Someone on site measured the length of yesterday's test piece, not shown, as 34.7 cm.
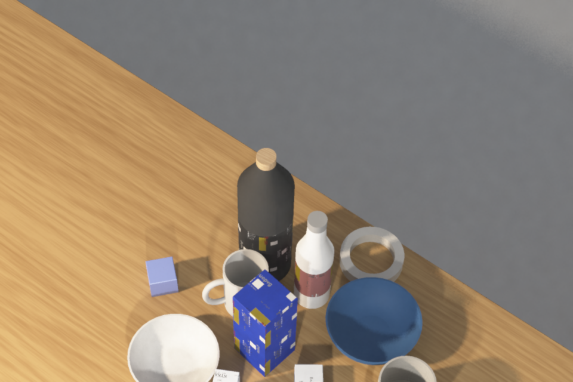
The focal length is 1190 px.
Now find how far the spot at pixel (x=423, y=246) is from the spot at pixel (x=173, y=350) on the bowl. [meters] 1.29 m
